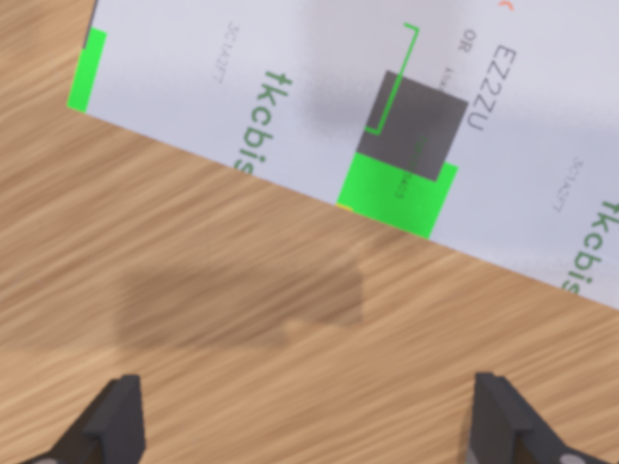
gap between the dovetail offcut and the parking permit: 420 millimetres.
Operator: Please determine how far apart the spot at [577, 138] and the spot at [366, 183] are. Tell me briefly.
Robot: About 86 millimetres, straight-line.
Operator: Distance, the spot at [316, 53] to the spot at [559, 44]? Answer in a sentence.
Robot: My estimate is 95 millimetres.
